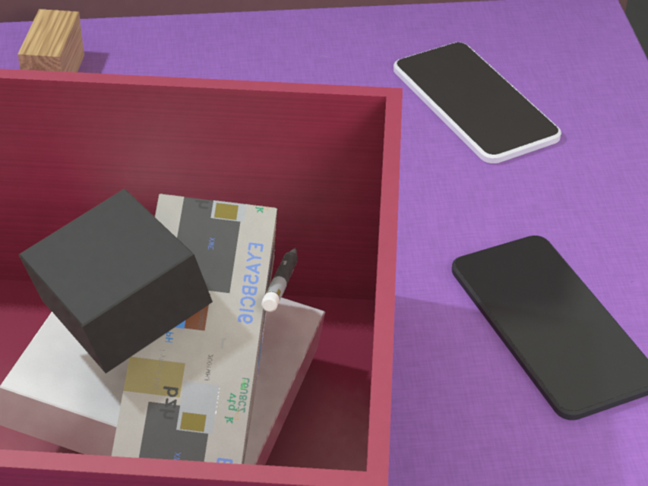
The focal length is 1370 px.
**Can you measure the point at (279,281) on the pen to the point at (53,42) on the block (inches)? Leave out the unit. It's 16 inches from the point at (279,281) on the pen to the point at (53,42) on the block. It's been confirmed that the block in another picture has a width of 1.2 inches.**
16

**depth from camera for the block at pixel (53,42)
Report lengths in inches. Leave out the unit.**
42.6

